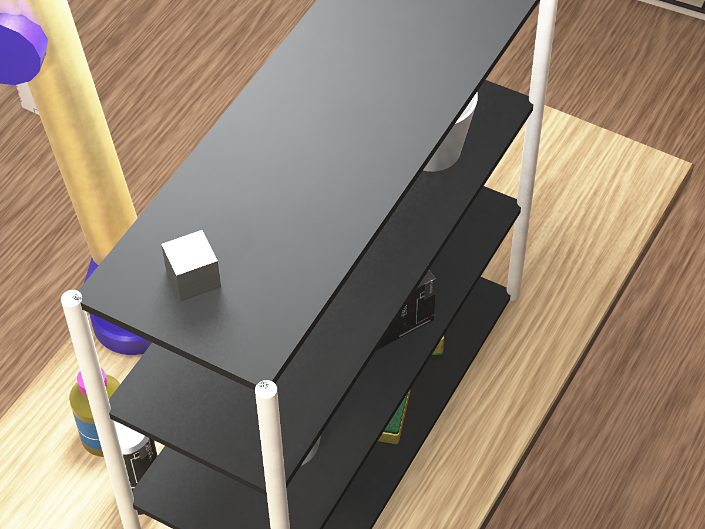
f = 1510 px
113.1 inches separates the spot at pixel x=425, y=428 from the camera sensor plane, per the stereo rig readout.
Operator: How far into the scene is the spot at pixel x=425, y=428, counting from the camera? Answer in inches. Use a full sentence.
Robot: The z-distance from the camera to the spot at pixel x=425, y=428 is 113.1 inches.
